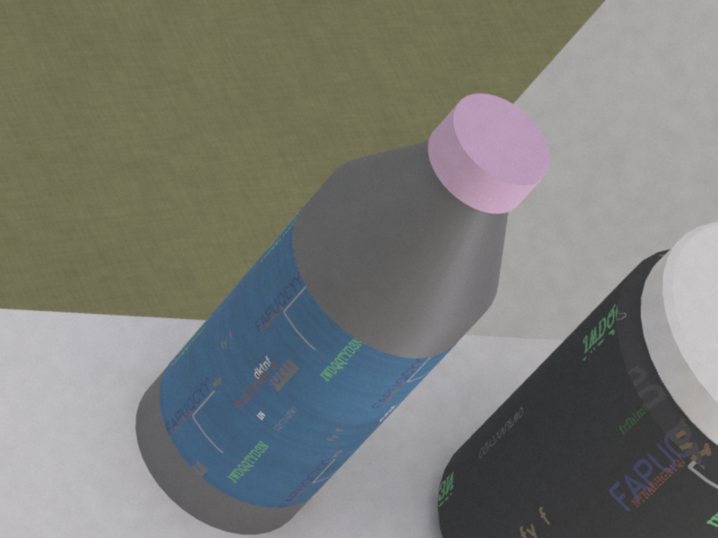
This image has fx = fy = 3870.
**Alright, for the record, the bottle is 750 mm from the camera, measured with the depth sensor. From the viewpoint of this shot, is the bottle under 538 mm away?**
no

